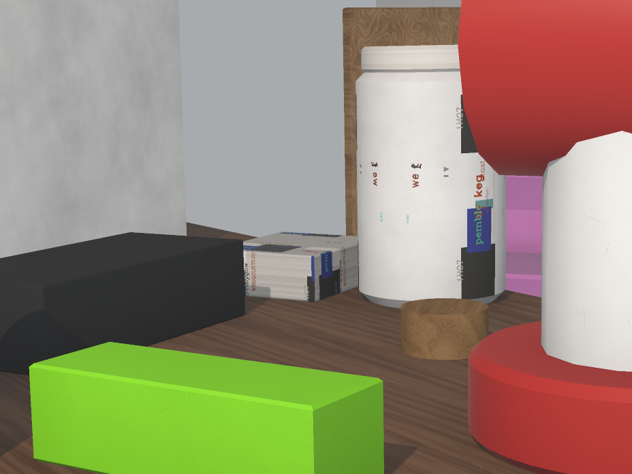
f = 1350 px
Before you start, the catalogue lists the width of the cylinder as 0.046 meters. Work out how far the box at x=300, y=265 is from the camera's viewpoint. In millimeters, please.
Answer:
That's 876mm.
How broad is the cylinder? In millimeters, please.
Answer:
No need to estimate: it's 46mm.
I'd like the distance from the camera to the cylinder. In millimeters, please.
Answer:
That's 705mm.
